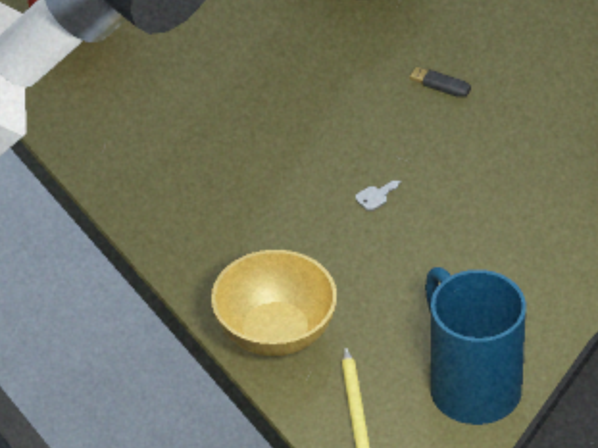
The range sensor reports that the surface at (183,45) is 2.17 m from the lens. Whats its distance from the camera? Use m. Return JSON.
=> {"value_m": 2.17}
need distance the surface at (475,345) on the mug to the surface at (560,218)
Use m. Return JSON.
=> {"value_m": 0.2}
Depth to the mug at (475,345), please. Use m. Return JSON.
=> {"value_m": 1.88}
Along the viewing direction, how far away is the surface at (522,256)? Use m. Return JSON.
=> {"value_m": 2.03}
